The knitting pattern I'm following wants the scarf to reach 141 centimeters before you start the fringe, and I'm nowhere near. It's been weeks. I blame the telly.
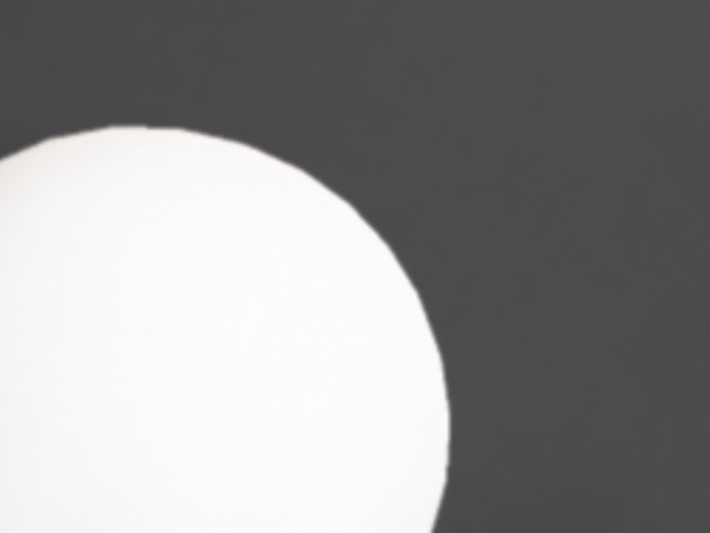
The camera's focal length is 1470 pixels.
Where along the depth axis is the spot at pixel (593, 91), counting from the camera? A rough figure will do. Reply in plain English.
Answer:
Estimated at 24 centimeters.
